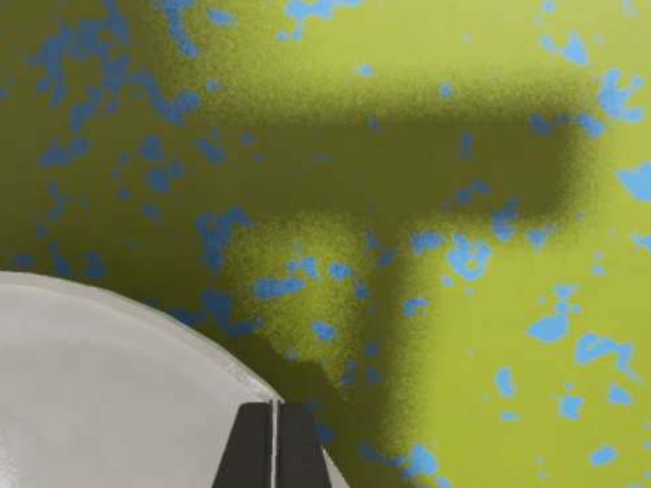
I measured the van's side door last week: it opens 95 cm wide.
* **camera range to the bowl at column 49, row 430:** 21.8 cm
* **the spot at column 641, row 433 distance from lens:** 18.3 cm
